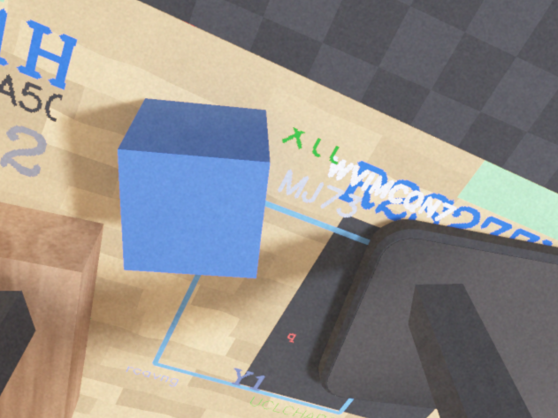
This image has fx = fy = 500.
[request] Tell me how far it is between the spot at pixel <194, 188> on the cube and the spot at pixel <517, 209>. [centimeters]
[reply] 9.5 cm or so.
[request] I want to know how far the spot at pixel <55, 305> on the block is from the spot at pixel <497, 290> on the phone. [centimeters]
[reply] Estimated: 12.2 cm.
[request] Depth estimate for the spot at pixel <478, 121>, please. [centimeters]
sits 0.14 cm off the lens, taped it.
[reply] It looks closer to 12.8 cm, so I'd double-check that 0.14 cm.
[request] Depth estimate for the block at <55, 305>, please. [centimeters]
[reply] About 12.4 cm.
